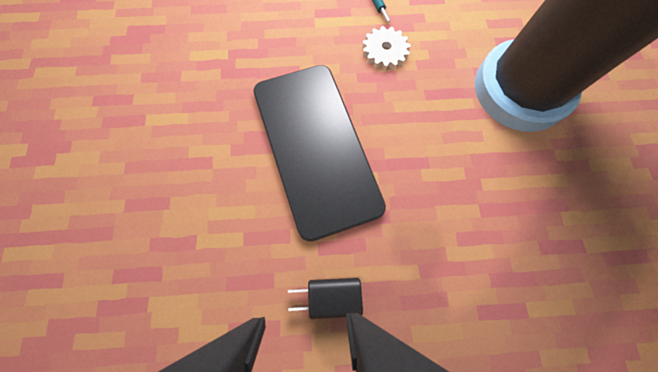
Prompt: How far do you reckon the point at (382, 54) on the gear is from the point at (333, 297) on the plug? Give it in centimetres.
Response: 22.7 cm

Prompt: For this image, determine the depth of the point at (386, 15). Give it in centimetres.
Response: 32.3 cm

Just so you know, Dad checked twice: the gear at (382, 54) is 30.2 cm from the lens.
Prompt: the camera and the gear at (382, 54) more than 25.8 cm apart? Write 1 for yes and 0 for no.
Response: 1

